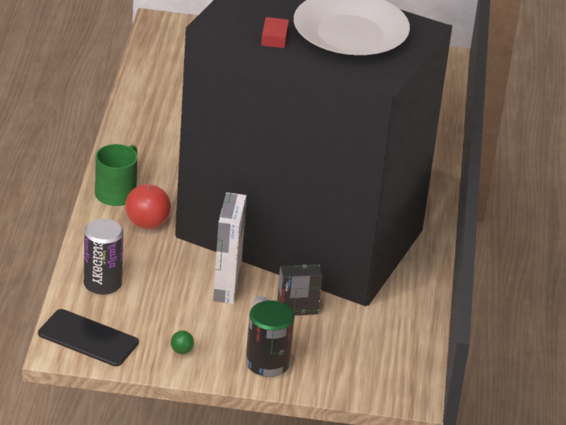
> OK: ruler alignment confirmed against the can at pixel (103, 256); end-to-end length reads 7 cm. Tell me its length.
7 cm
